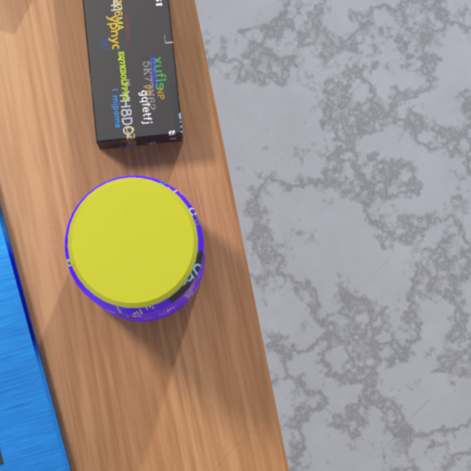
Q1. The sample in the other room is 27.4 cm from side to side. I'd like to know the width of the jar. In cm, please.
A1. Roughly 6.9 cm.

